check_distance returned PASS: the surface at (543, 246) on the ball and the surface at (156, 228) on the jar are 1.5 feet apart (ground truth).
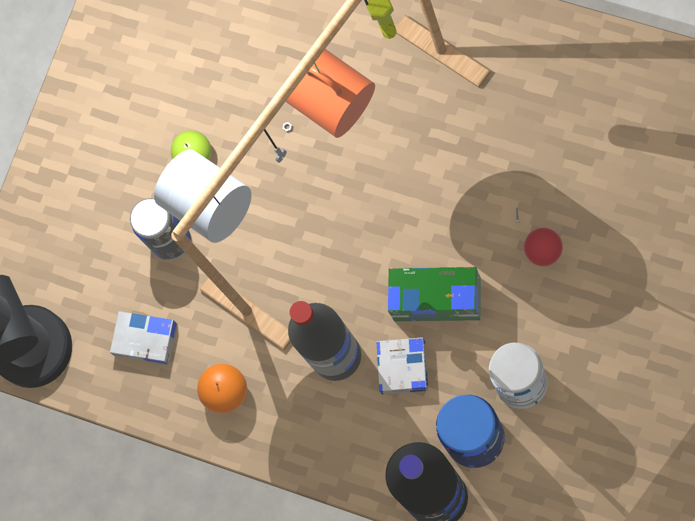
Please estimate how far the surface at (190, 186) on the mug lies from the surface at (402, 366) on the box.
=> 1.3 feet.
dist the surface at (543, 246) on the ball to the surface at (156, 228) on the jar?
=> 1.5 feet.
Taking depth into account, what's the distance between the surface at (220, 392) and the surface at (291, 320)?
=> 0.5 feet.
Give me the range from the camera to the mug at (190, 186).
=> 7.7 feet.
